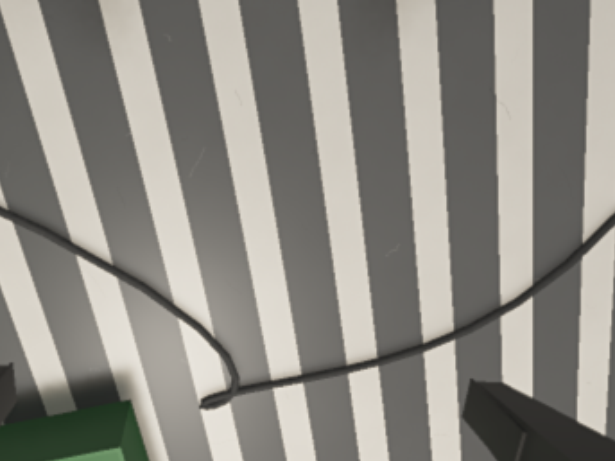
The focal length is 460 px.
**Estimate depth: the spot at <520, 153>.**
0.279 meters

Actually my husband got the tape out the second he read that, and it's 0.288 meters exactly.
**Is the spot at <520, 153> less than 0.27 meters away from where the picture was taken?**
No

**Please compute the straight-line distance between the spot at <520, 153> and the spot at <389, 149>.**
0.073 meters

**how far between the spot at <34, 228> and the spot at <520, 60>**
0.272 meters

